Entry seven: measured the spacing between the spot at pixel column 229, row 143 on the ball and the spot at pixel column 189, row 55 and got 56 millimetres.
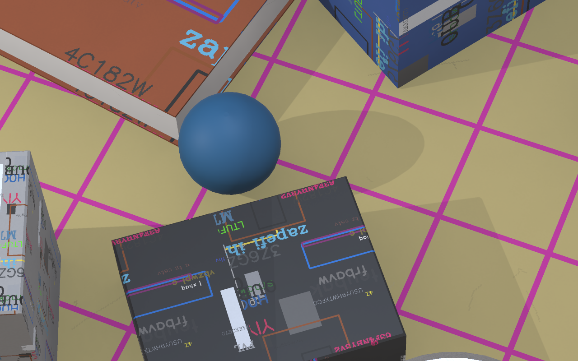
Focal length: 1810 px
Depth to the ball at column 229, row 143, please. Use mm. 674 millimetres from the camera.
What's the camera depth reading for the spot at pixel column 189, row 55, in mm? The depth is 714 millimetres.
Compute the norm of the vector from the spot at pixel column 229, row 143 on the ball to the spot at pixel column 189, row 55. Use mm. Using the given value, 56 millimetres.
